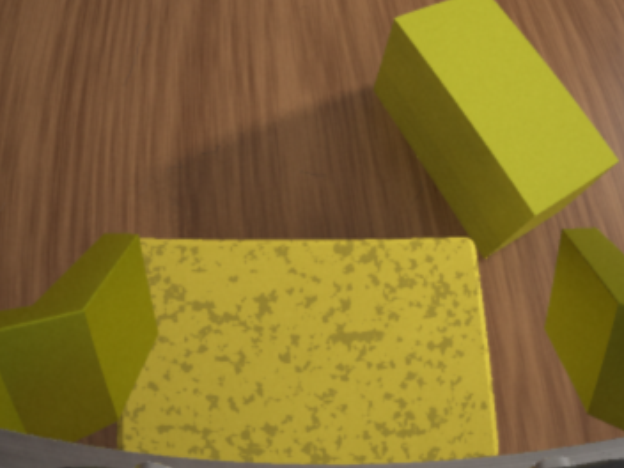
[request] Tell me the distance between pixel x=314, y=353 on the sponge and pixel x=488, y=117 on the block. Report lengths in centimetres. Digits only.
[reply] 8.6
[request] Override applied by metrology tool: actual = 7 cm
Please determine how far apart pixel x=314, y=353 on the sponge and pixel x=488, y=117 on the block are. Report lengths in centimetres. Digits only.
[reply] 7
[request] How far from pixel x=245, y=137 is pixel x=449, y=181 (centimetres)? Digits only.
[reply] 6.1
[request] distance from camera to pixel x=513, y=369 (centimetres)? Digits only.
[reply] 14.3
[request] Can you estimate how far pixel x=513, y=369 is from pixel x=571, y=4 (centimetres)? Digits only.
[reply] 14.7
